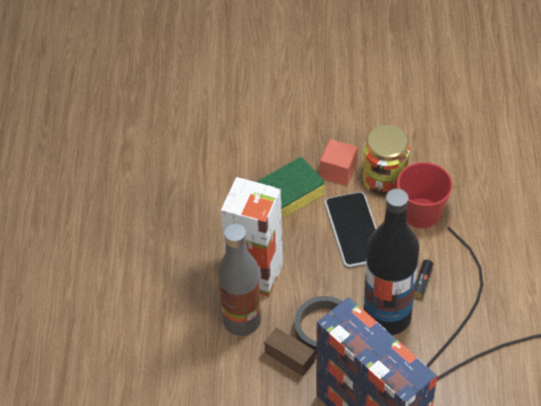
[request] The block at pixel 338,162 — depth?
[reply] 2.19 meters.
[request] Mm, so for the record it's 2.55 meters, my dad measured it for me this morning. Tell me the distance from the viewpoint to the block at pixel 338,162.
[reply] 2.55 meters.
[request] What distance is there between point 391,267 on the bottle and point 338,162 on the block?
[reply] 0.4 meters.
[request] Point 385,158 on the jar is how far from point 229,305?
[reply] 0.42 meters.
